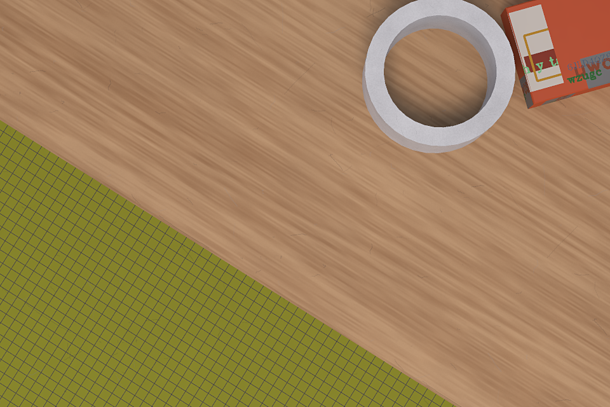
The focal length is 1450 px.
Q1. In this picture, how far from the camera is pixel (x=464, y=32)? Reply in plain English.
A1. Pixel (x=464, y=32) is at a depth of 1.01 meters.

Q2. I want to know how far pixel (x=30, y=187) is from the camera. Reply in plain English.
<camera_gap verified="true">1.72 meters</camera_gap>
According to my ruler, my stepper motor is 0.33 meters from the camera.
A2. Seen from the camera, pixel (x=30, y=187) lies at a depth of 1.72 meters.

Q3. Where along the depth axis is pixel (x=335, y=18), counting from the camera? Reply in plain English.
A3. Pixel (x=335, y=18) has a depth from the camera of 1.03 meters.

